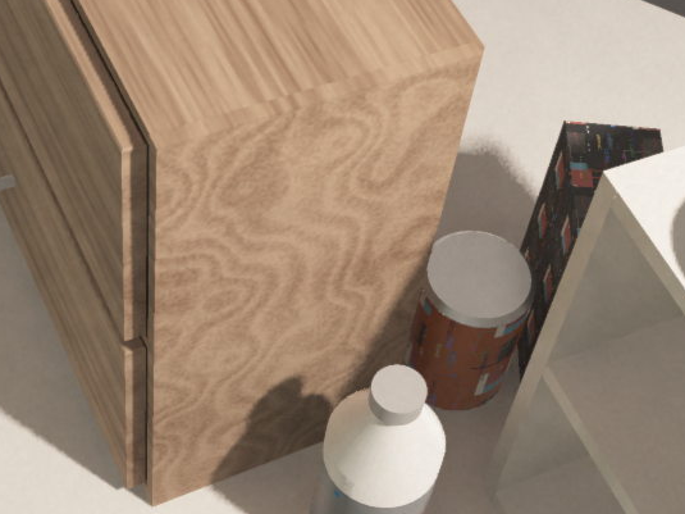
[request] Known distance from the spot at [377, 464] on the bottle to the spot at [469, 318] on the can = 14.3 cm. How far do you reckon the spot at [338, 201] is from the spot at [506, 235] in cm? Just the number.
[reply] 37.2
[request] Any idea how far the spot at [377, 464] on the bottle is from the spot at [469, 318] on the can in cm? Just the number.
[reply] 14.3
